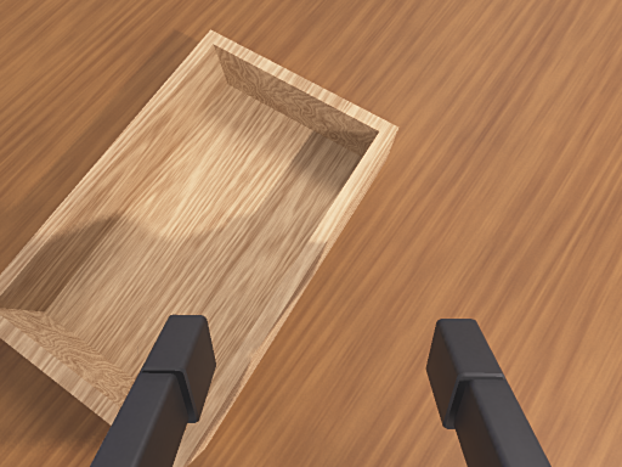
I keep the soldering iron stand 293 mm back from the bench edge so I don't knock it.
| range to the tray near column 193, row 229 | 171 mm |
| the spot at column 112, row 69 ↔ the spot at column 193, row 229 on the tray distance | 110 mm |
